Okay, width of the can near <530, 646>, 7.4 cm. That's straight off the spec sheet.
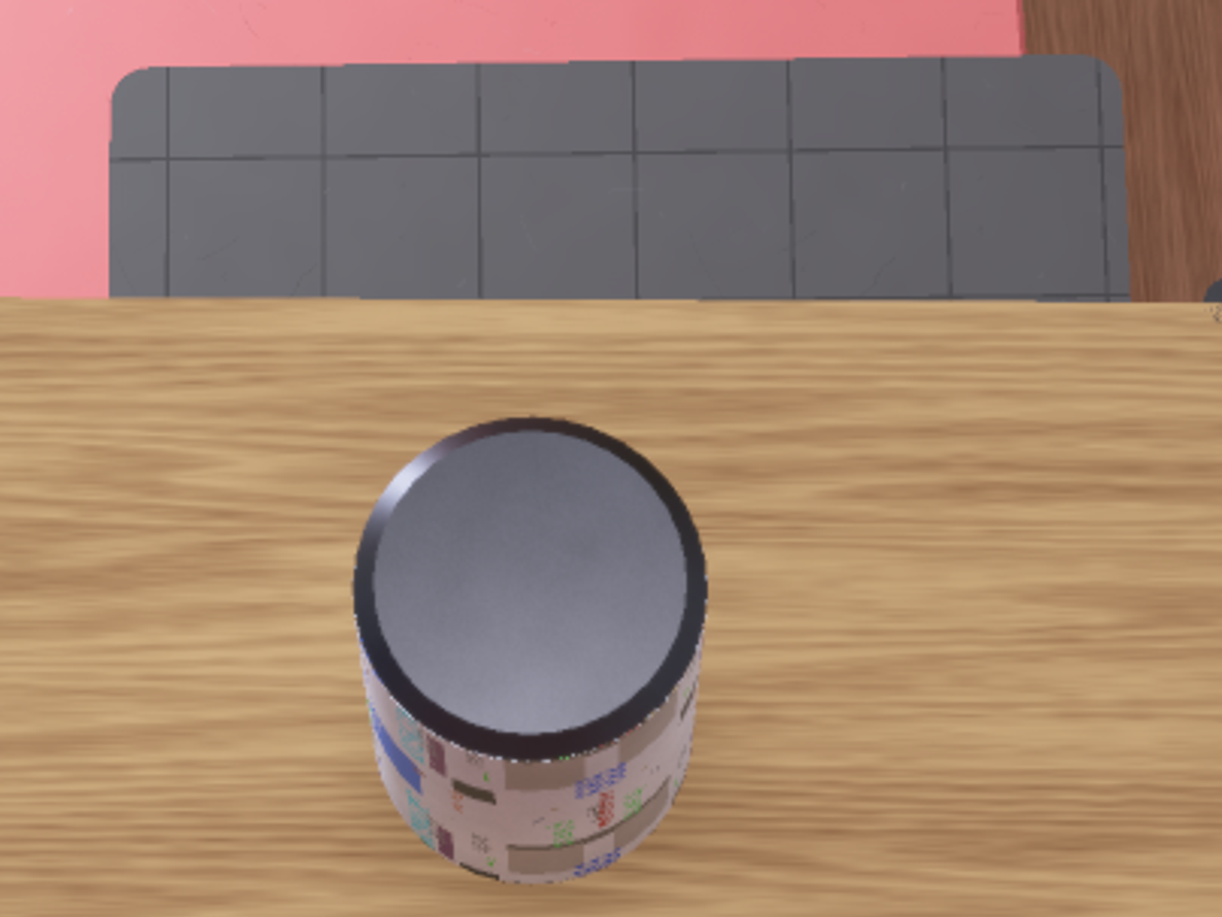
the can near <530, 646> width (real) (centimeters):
7.4
